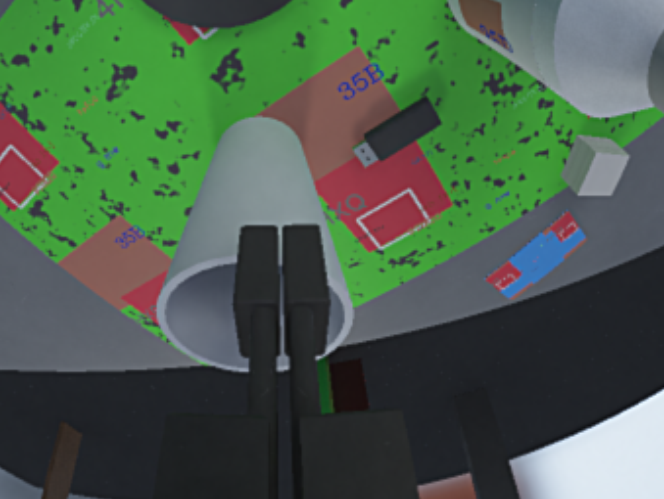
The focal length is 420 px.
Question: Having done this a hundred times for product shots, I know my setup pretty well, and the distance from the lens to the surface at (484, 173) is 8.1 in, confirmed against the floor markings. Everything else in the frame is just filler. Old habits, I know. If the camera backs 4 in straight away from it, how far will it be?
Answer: 12.1 in.

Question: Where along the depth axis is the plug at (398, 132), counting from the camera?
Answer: 6.9 in.

